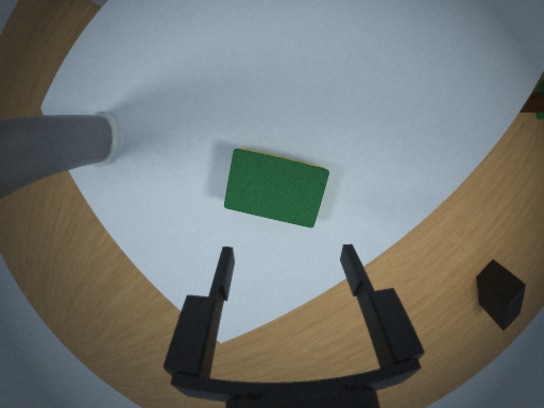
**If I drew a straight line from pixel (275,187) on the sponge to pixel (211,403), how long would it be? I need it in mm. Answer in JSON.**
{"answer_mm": 2702}

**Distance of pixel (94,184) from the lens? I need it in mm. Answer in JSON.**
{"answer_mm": 291}

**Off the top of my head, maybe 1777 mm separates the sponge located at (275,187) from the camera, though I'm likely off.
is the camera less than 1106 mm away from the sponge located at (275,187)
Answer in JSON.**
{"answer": true}

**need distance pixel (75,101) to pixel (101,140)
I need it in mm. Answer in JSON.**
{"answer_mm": 165}

